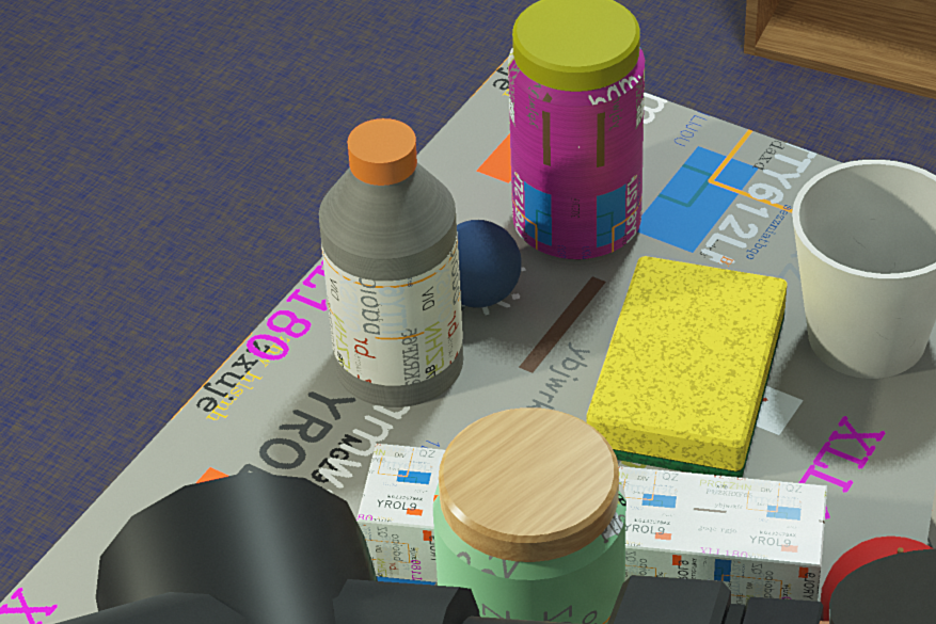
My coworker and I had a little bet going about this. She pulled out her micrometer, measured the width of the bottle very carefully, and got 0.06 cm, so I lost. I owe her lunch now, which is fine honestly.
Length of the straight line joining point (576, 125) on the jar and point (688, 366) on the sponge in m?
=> 0.126 m
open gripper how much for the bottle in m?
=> 0.06 cm can't be right. It looks like about 0.06 m.
